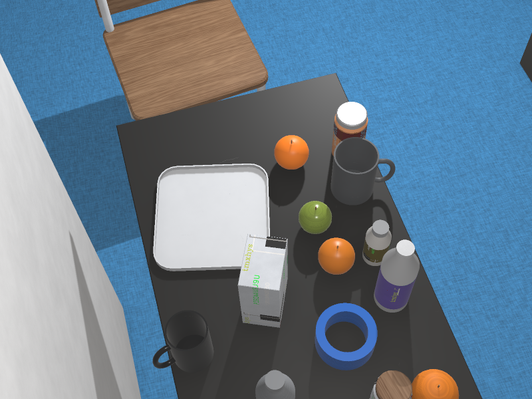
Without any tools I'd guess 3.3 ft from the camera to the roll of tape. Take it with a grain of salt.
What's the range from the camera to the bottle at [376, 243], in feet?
4.3
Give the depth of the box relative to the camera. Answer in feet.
4
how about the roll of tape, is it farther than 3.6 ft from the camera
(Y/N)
Y
